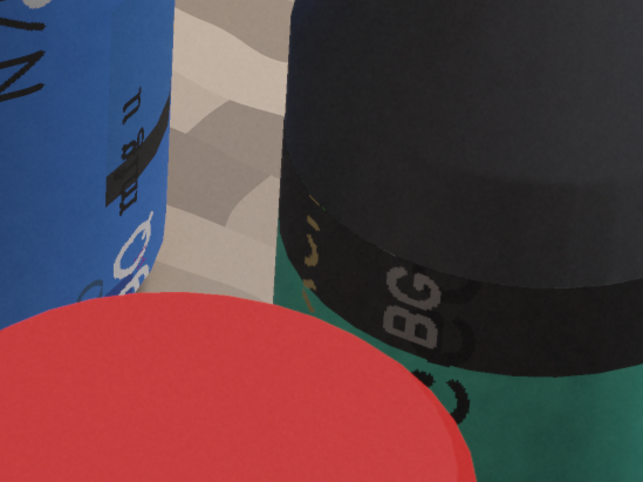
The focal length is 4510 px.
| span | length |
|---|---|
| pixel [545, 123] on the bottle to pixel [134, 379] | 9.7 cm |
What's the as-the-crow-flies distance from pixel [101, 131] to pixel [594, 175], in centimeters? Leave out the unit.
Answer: 12.4
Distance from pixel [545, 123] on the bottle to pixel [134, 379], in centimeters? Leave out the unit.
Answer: 9.7
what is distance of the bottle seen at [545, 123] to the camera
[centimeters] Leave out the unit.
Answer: 48.4
